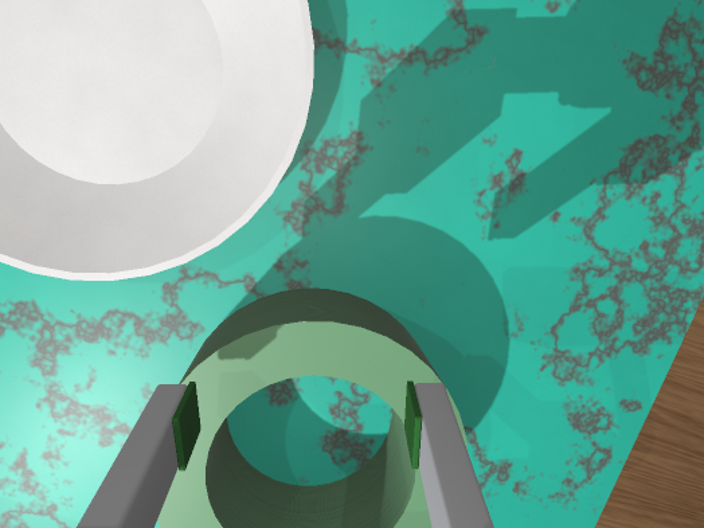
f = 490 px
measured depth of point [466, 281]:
0.22 m
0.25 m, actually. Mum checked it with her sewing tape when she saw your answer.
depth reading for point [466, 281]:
0.25 m
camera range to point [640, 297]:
0.261 m
